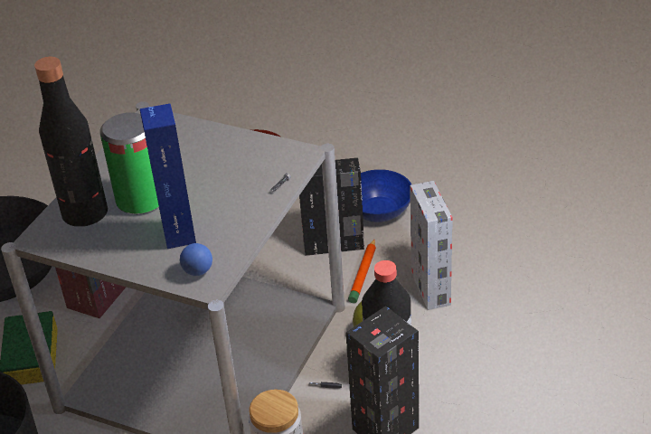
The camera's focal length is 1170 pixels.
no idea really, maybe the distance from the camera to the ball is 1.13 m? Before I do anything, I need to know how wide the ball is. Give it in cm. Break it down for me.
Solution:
Distance ≈ 142.1 cm
Endpoints: (180, 259), (212, 259)
Size in pixels = 212 - 180 = 32 px
Physical size = distance · size in pixels / focal length = 142.1 · 32 / 1170 = 3.9 cm
